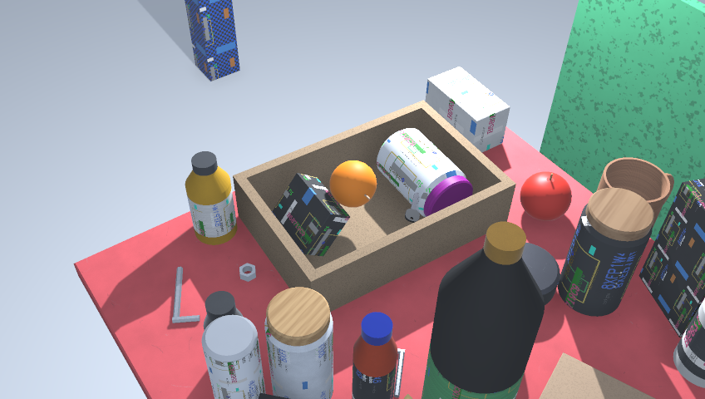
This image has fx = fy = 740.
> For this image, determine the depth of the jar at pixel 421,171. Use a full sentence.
The jar at pixel 421,171 has a depth from the camera of 37.4 inches.
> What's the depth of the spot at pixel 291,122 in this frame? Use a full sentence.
The range from the camera to the spot at pixel 291,122 is 100 inches.
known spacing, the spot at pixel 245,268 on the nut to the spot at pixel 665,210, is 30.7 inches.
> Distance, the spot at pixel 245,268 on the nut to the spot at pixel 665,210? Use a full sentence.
The straight-line distance between the spot at pixel 245,268 on the nut and the spot at pixel 665,210 is 30.7 inches.
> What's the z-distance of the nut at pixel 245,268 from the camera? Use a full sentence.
The camera sees the nut at pixel 245,268 at a depth of 36.3 inches.
